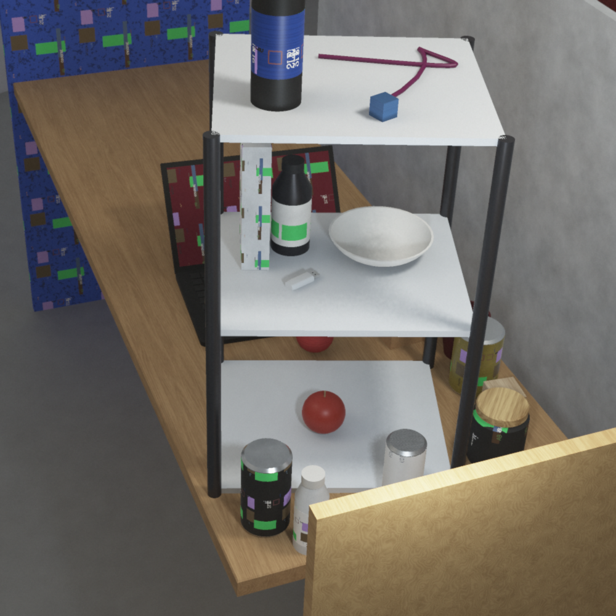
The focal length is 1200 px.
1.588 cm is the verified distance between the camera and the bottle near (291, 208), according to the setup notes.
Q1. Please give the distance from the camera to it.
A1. About 1.588 meters, going by the photo. Is 1.588 cm a typo?

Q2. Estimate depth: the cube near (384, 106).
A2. ~1.363 meters.

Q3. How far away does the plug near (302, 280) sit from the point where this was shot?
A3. ~1.568 meters.

